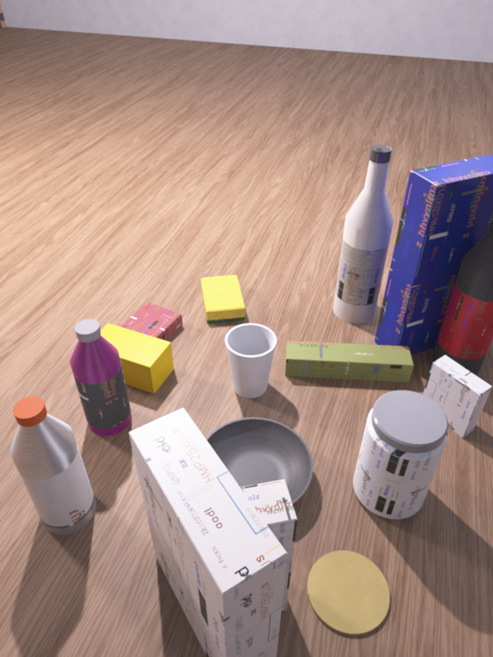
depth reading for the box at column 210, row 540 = 379 mm
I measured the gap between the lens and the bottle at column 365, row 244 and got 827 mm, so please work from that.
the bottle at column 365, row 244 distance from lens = 827 mm
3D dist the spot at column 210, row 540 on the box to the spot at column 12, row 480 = 409 mm
